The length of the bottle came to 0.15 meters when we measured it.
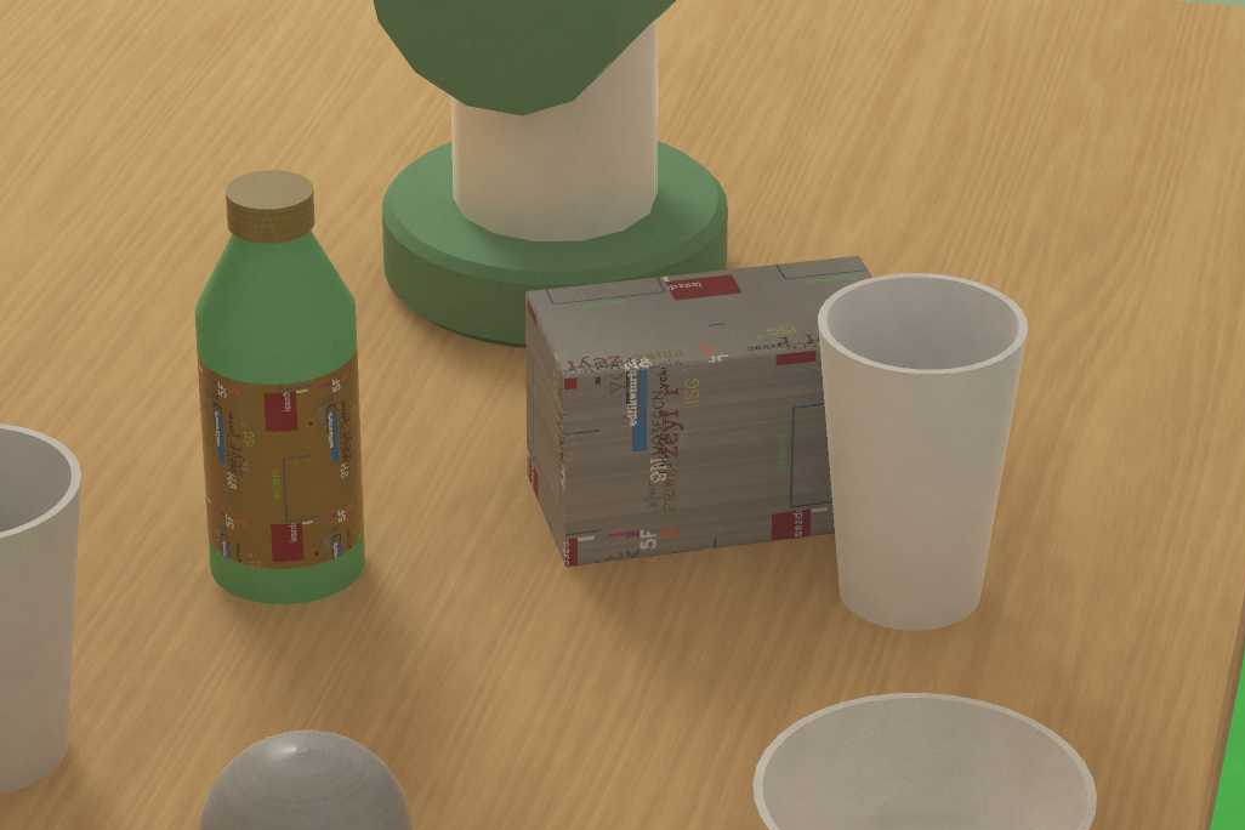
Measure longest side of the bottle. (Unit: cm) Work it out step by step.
True span = 15.0 cm (as stated)
Answer: 15.0 cm
